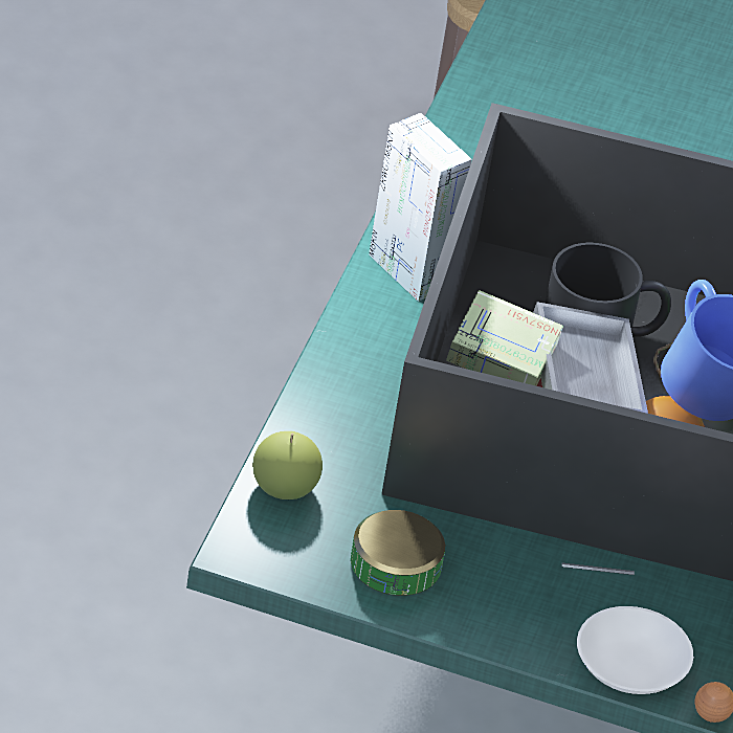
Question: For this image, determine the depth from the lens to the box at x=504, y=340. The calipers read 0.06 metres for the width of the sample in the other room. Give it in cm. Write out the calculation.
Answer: Real span ~ 8.7 cm
Opposite edges: (461, 325), (546, 360)
Span in the image = sqrt((546 - 461)**2 + (360 - 325)**2) = 92 px
Focal length ~ 4490 px
Distance = focal length * real span / span in the image = 4490 * 8.7 / 92 = 424.6 cm
